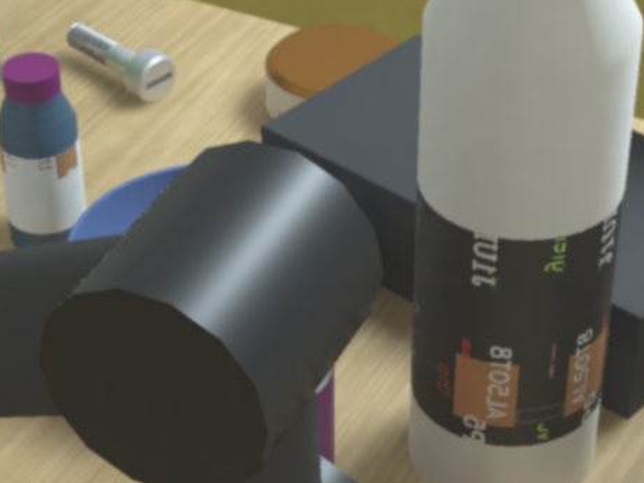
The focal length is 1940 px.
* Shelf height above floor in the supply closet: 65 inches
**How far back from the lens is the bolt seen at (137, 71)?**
Roughly 45.5 inches.

